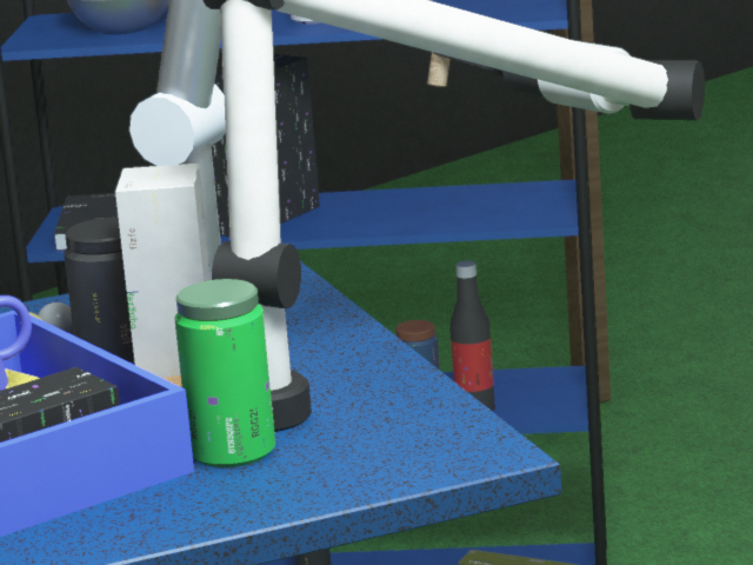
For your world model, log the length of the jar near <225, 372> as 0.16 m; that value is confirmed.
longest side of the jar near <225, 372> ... 0.16 m
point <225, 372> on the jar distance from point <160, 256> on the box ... 0.21 m
